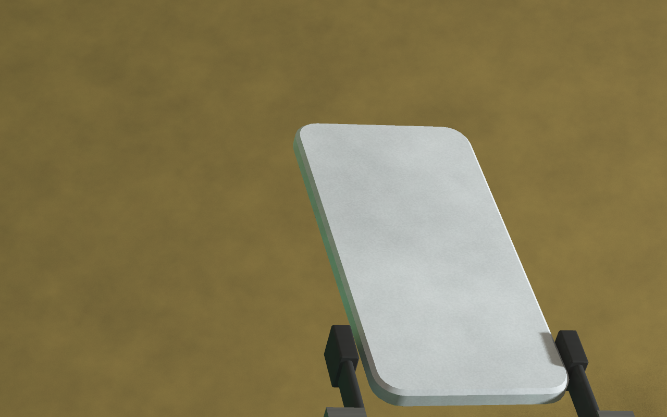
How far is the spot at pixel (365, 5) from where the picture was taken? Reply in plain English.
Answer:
Somewhere near 90.4 in.
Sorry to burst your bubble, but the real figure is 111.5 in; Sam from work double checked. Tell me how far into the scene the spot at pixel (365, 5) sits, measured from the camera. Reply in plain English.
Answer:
The depth is 111.5 in.
